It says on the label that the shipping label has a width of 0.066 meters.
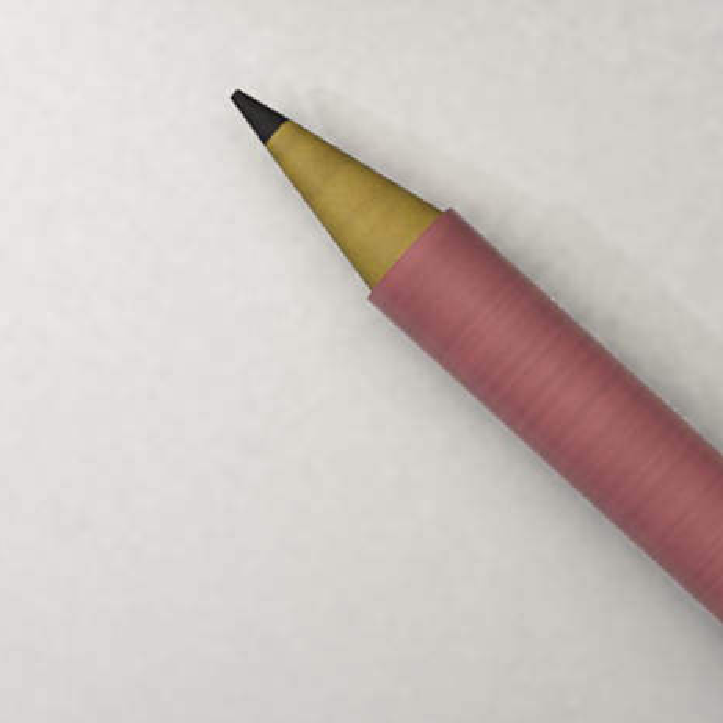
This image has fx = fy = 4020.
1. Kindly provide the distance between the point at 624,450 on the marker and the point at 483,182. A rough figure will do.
~0.05 meters
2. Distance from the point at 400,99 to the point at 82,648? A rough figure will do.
~0.09 meters
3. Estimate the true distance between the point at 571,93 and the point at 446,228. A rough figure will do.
~0.03 meters
